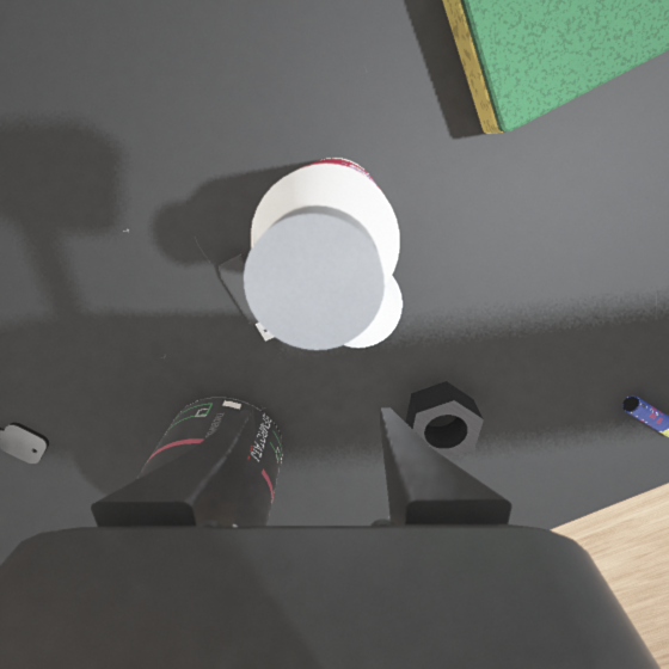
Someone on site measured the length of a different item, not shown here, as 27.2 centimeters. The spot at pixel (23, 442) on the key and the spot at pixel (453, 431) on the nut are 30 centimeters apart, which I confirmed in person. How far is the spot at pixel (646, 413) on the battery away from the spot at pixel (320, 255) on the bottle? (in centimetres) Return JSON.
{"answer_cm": 25.9}
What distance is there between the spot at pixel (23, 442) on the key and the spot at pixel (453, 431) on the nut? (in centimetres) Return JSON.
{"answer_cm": 30}
